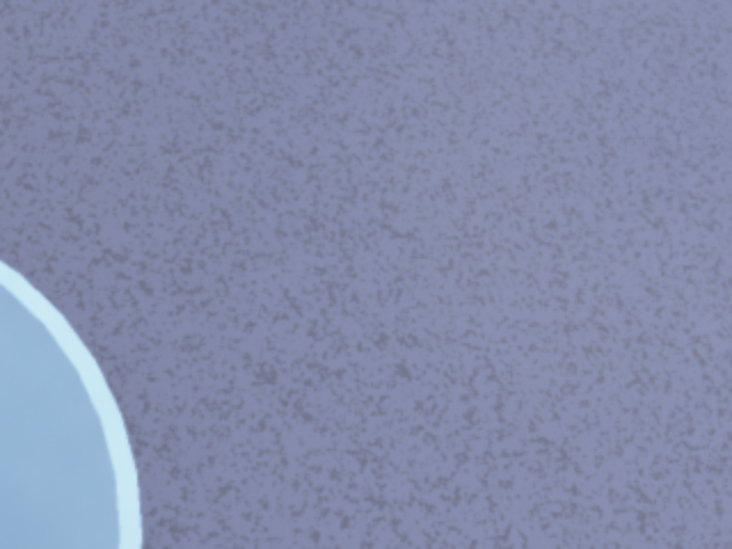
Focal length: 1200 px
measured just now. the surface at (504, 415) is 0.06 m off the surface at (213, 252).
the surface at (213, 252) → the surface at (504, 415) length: 0.06 m
